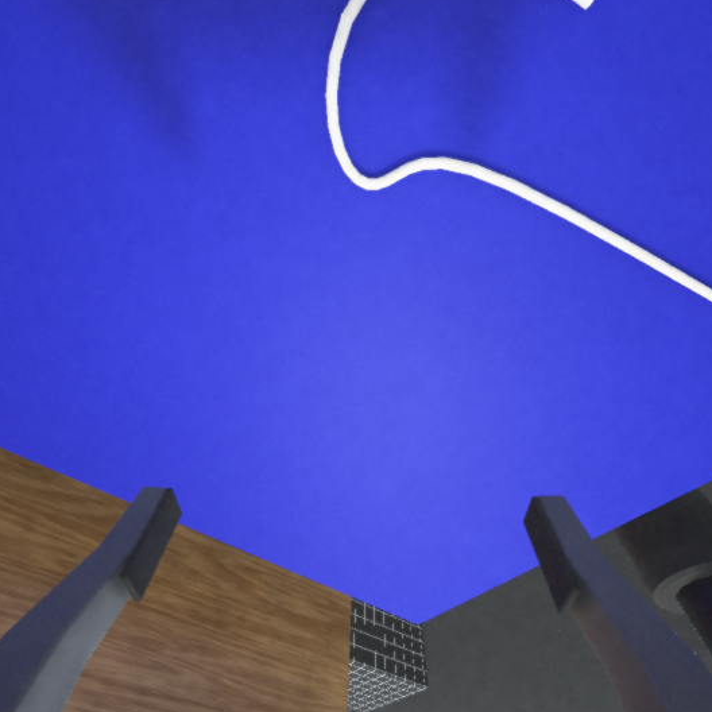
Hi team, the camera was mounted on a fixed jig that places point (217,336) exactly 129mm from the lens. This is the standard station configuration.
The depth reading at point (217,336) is 129mm.
